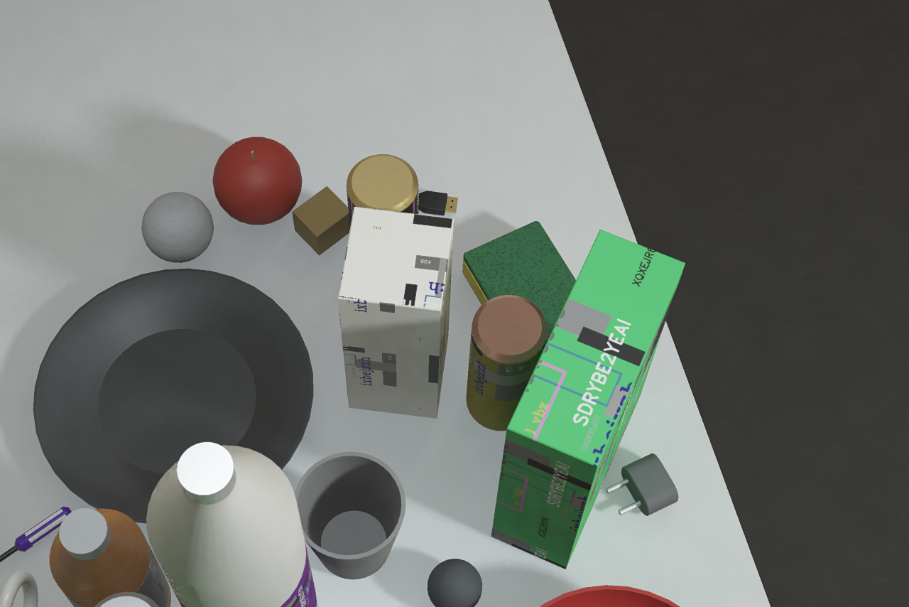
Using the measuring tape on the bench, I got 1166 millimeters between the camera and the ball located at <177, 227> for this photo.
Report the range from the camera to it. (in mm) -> 1166
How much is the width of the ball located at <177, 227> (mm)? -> 56
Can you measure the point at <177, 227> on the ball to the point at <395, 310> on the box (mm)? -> 253
